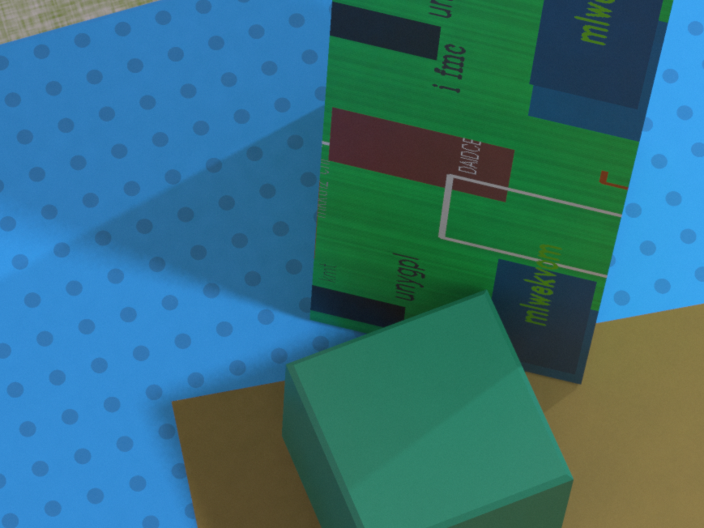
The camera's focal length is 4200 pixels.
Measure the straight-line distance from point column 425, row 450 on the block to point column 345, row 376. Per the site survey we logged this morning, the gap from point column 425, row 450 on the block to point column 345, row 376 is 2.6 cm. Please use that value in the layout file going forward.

2.6 cm.

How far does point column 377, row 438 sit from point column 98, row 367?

9.2 cm.

